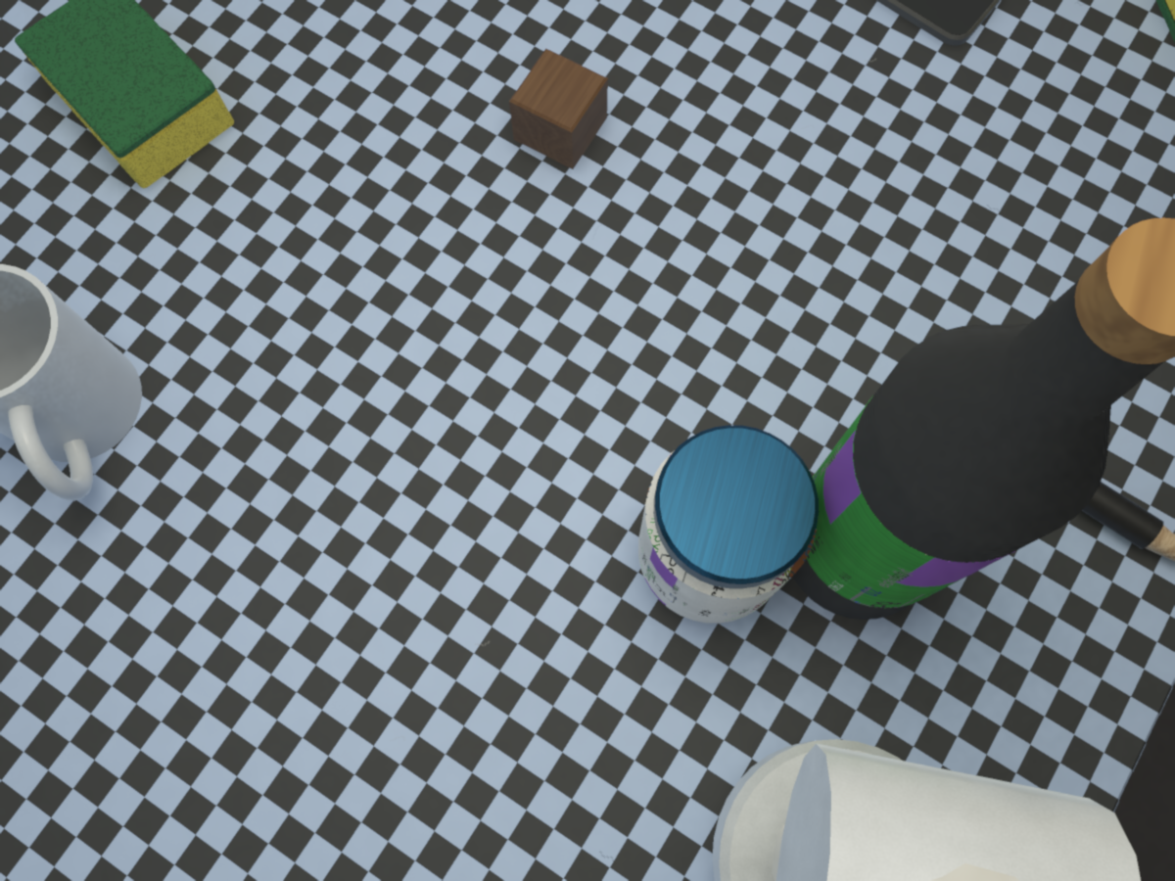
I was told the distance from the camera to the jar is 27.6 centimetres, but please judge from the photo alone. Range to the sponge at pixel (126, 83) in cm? 56.9 centimetres.
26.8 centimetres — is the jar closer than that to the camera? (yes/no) No.
